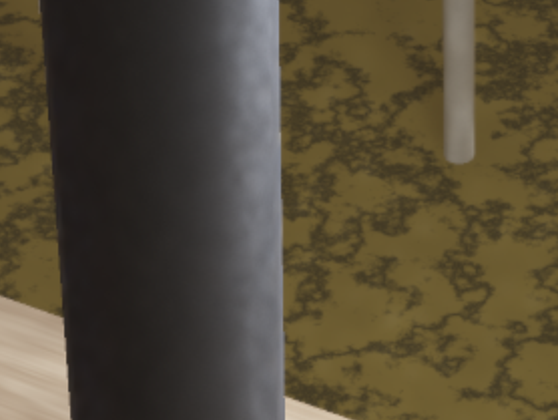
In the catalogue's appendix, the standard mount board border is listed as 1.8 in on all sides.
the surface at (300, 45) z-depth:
103.4 in.
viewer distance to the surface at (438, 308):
90.1 in.
